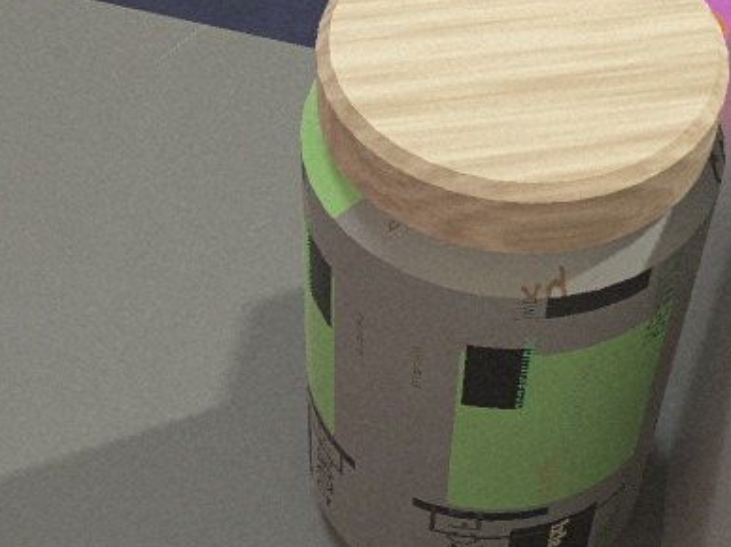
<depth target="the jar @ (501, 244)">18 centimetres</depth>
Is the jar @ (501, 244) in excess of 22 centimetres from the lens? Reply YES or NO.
NO
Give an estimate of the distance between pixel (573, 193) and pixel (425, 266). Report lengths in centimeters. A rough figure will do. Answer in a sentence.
I get 2 centimetres.
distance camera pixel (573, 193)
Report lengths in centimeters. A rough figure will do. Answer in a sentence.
That's 17 centimetres.
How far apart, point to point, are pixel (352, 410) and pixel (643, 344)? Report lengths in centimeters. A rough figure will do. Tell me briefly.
4 centimetres
